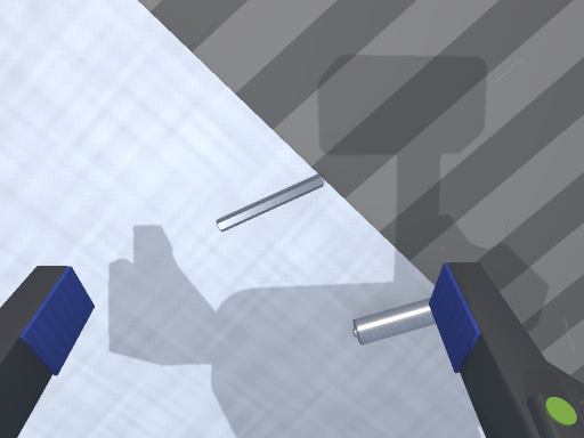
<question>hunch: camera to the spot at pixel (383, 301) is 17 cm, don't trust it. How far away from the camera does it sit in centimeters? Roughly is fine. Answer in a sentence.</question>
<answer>Its depth is about 15 cm.</answer>
